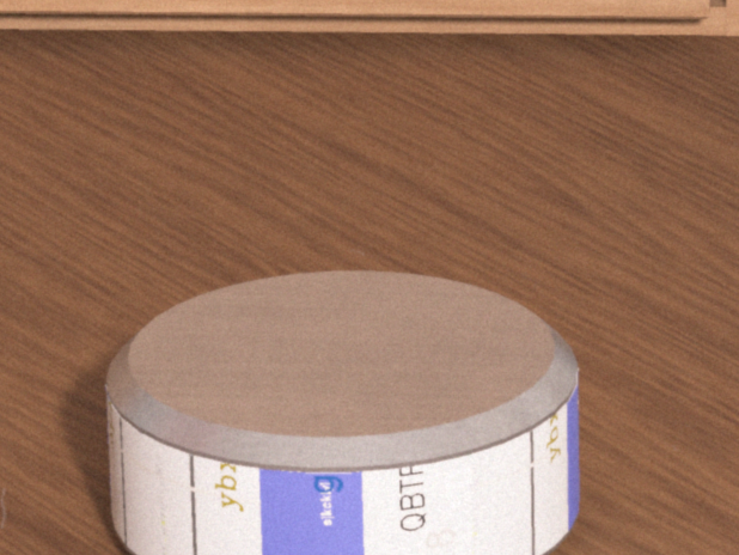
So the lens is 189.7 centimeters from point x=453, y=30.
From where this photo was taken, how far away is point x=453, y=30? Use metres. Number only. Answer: 1.897
